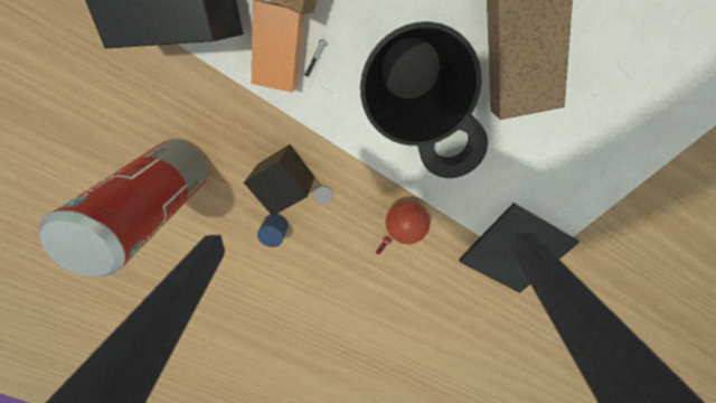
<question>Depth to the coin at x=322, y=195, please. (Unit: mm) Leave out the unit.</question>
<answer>335</answer>
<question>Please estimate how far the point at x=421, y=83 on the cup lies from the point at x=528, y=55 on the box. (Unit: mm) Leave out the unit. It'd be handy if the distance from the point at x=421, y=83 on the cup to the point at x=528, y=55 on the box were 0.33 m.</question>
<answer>78</answer>
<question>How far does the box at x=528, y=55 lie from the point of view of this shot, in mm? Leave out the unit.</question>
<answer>237</answer>
